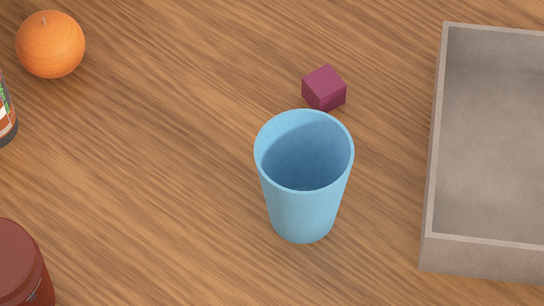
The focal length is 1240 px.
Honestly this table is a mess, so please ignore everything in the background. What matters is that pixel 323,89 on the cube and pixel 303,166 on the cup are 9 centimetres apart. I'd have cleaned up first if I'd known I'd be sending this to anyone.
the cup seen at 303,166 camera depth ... 111.9 centimetres.
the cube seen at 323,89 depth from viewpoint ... 117 centimetres.
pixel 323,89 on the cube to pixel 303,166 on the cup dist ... 9 centimetres.
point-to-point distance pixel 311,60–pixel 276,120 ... 18.3 centimetres.
